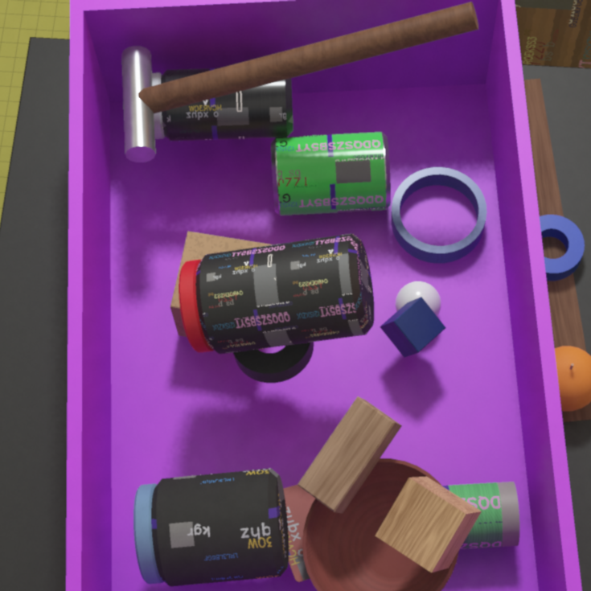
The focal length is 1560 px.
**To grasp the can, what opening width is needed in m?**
Around 0.07 metres across.

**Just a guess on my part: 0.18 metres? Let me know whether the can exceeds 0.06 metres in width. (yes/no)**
yes

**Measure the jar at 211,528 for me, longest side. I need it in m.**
About 0.13 metres.

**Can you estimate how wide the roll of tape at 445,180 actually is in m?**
About 0.09 metres across.

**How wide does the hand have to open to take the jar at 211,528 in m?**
Approximately 0.09 metres.

